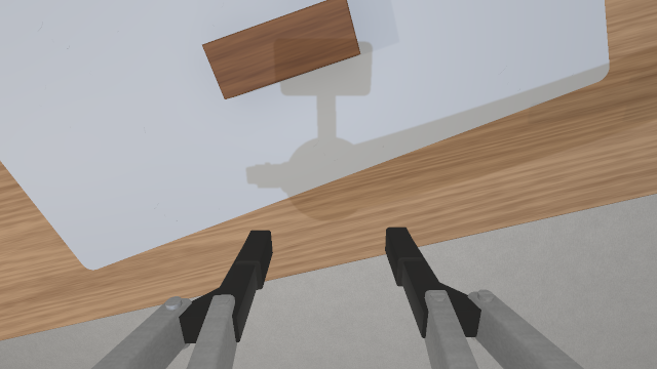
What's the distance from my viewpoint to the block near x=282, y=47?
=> Around 22.1 cm
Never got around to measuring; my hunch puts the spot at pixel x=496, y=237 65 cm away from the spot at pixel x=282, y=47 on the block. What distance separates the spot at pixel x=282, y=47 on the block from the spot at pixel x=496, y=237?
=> Around 120.2 cm
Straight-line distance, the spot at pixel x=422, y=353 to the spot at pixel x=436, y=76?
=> Around 143.5 cm
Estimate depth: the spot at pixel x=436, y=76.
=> Around 25.3 cm
